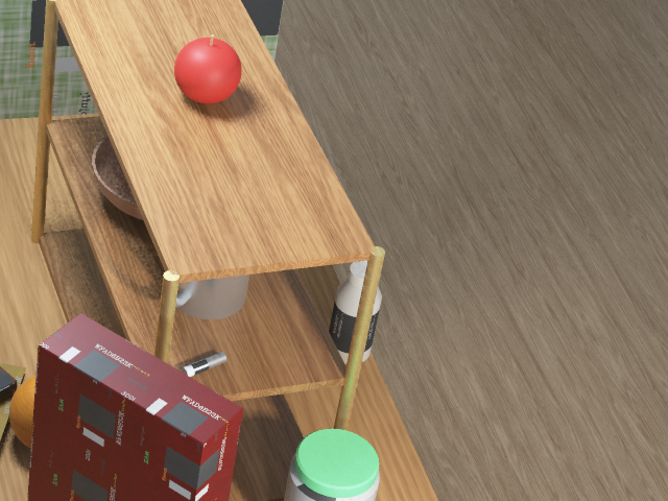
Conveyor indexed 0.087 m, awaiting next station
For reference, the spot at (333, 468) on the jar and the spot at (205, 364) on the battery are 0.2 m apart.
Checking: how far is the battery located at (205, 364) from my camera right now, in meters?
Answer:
2.41 m.
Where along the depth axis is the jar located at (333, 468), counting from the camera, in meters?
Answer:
2.4 m.
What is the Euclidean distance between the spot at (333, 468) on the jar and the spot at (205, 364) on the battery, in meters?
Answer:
0.2 m.
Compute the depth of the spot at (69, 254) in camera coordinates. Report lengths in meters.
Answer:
2.86 m.
